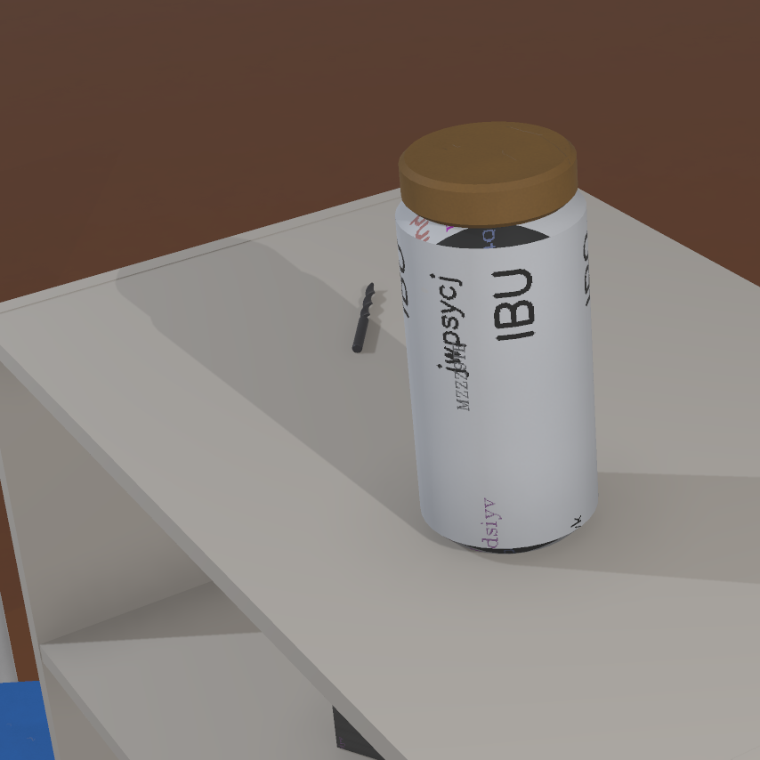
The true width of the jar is 6.1 centimetres.
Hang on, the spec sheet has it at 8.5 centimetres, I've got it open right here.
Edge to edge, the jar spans 8.5 centimetres.
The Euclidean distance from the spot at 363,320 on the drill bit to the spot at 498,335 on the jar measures 29.3 centimetres.
